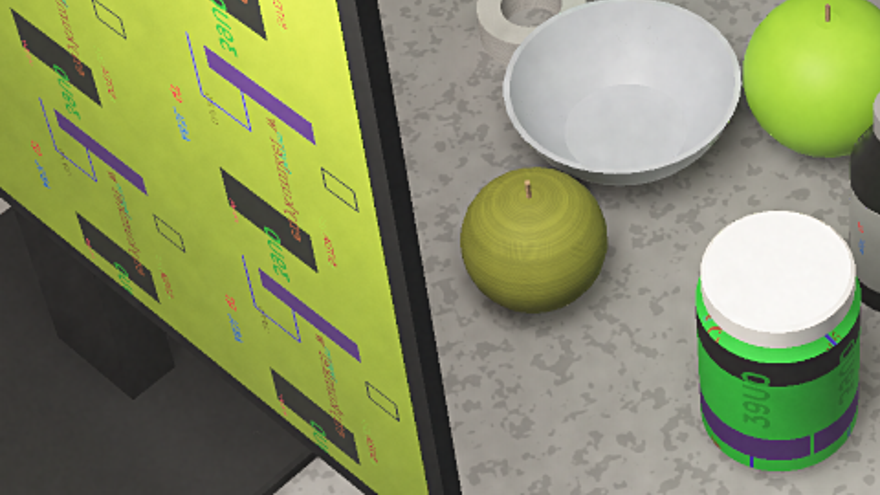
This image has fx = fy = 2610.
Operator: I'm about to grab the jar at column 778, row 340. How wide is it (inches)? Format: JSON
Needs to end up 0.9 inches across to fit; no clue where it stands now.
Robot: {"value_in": 2.8}
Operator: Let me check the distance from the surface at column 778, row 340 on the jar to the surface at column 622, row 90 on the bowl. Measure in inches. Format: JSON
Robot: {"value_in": 10.3}
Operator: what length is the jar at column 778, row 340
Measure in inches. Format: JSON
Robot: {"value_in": 4.7}
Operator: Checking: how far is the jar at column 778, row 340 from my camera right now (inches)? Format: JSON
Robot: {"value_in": 43.6}
